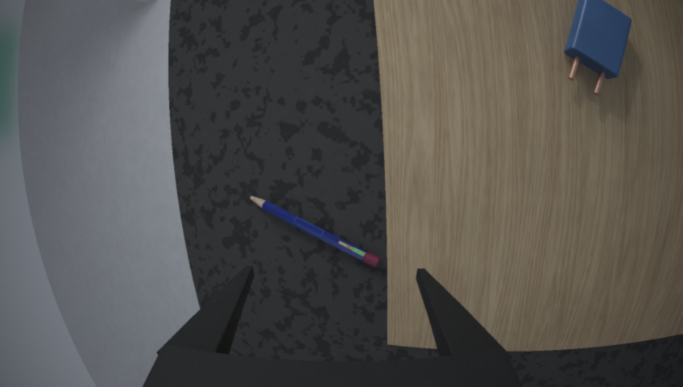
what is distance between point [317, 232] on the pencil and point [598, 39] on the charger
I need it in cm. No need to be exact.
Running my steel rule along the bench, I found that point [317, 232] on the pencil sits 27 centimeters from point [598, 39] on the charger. 27 centimeters
